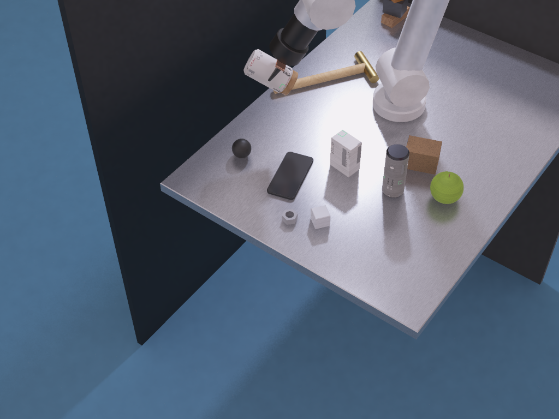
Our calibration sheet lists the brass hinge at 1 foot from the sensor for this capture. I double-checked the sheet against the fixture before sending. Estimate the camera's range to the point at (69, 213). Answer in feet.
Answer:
10.7
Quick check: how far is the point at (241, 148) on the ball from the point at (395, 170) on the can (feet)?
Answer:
1.3
